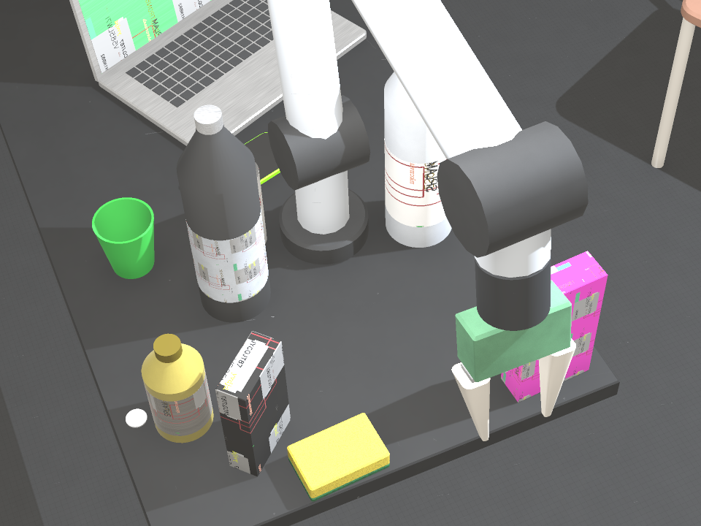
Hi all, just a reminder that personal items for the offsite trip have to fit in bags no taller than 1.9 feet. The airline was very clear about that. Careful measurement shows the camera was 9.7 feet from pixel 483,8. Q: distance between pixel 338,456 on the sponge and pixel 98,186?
1.6 feet.
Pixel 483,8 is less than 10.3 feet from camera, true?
Yep.
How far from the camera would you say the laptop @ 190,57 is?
5.5 feet.
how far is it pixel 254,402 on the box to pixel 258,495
0.4 feet.
